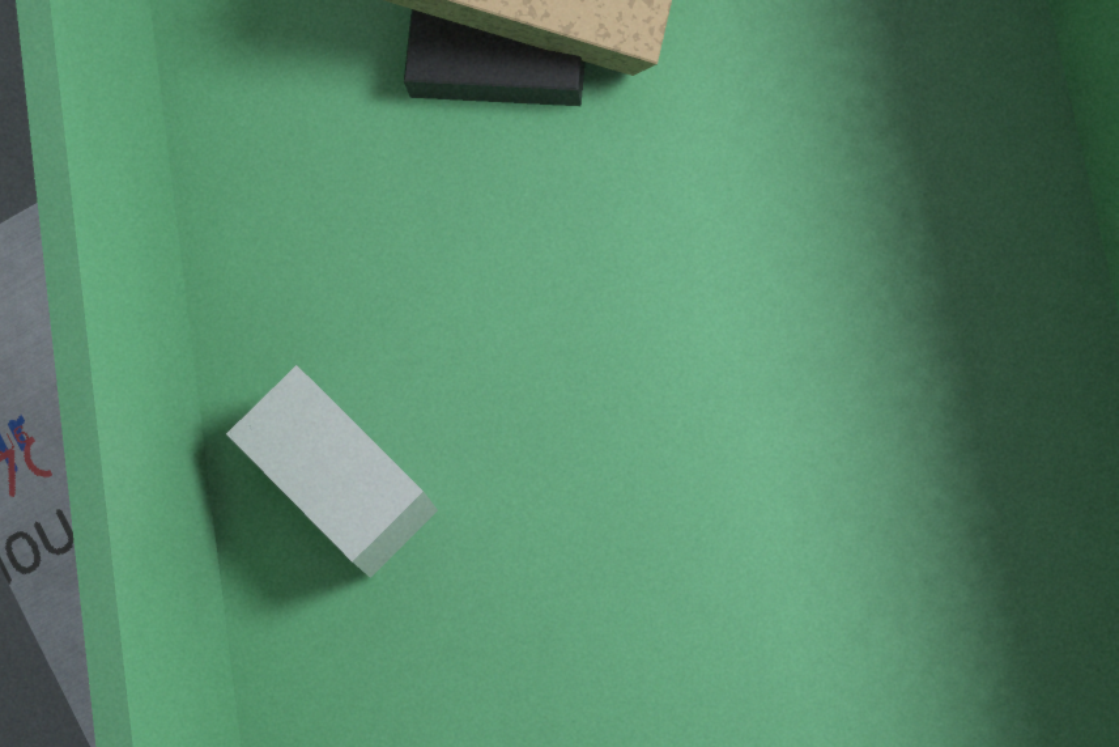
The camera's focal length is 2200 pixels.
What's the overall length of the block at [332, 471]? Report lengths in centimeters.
Maybe 8.1 cm.
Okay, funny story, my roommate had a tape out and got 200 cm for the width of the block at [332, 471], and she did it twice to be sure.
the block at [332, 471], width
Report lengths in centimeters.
I think there's been a mix-up: it looks like 3.9 cm, not 200 cm.
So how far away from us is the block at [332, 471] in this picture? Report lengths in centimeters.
Its depth is about 85.8 cm.
